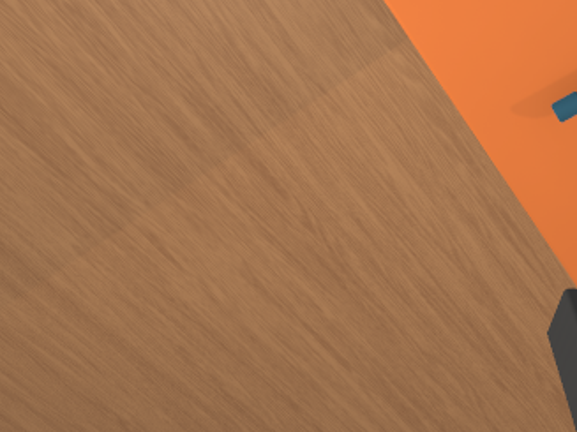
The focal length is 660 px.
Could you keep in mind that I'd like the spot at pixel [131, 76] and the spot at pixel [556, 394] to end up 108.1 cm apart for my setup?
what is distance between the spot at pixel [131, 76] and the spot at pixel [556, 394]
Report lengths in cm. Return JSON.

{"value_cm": 117}

